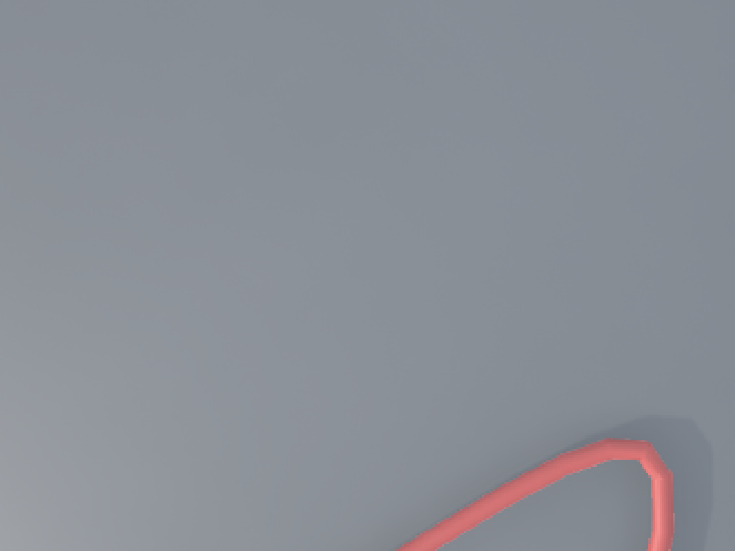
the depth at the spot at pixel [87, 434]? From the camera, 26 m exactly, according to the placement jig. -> It looks closer to 26.1cm, so I'd double-check that 26 m.
